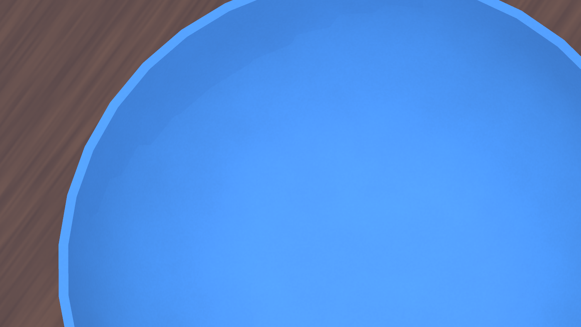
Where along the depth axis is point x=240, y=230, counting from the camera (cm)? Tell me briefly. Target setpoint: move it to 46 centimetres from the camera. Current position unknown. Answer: Depth: 74.2 centimetres.
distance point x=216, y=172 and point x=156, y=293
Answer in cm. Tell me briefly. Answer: 4.6 centimetres
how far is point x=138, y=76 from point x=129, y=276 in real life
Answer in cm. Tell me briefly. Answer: The distance is about 6.4 centimetres.
